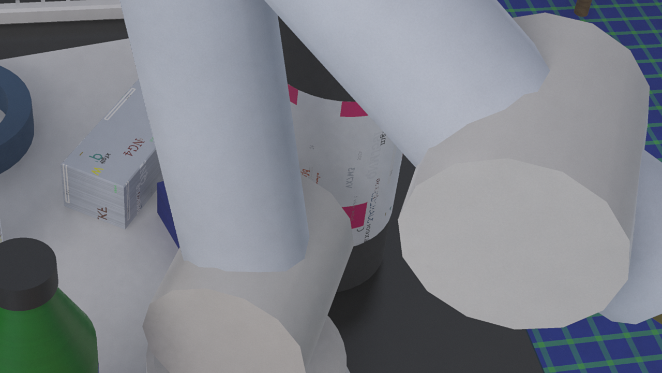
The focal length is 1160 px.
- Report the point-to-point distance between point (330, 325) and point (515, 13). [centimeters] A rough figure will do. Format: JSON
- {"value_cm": 169}
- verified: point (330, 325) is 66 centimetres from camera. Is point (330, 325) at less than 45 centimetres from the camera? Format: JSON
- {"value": false}
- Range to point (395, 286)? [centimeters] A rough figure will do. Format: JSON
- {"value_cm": 74}
